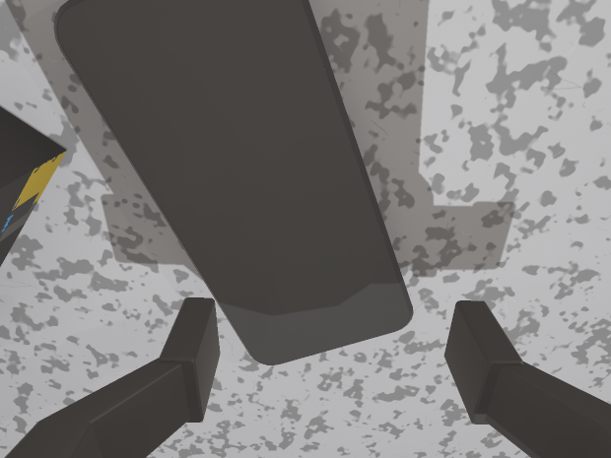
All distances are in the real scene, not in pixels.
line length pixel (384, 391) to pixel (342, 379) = 2 cm
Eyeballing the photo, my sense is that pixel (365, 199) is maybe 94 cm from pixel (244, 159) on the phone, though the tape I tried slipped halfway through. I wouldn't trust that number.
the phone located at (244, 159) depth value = 13 cm
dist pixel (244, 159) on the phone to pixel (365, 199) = 4 cm
